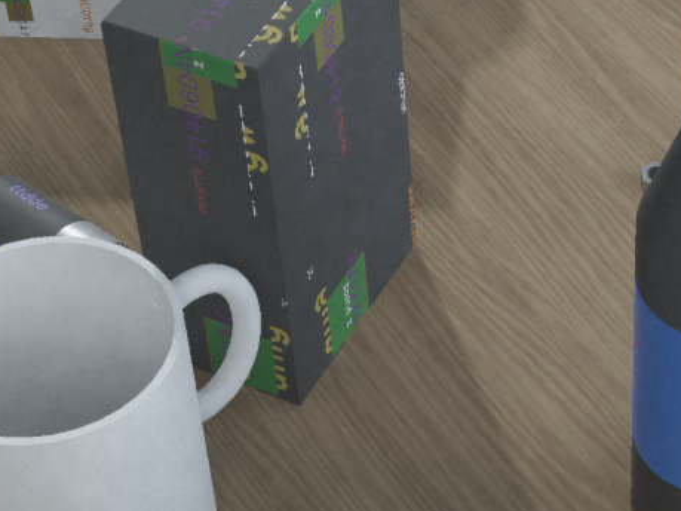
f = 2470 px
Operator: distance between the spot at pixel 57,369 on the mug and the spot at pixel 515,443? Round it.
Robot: About 17 centimeters
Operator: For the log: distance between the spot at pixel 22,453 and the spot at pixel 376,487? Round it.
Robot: About 15 centimeters
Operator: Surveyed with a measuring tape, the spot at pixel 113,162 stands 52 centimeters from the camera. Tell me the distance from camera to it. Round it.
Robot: 52 centimeters
